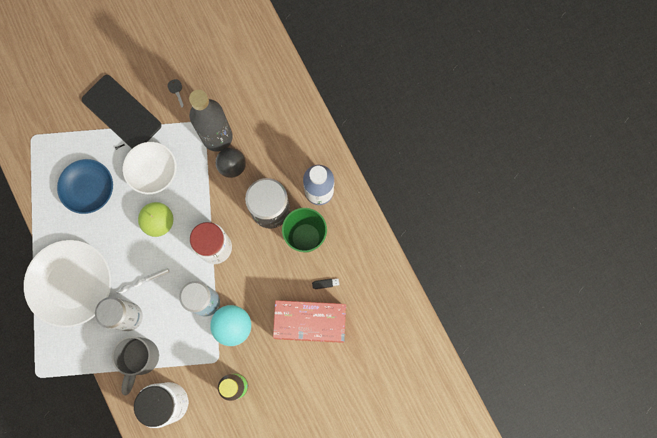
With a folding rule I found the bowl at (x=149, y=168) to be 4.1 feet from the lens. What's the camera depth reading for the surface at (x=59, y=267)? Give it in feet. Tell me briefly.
4 feet from the camera.
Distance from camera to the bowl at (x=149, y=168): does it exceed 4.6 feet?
no
